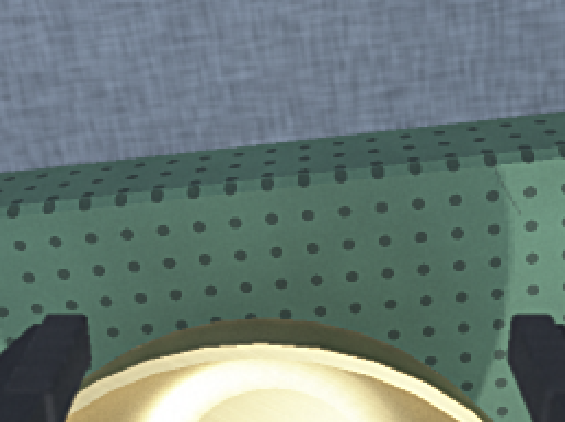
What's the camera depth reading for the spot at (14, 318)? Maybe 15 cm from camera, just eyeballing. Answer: approximately 19.3 cm
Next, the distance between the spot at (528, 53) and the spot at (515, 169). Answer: approximately 67.8 cm
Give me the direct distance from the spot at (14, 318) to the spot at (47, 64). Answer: approximately 68.5 cm
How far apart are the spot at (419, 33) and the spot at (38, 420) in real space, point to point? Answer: approximately 75 cm
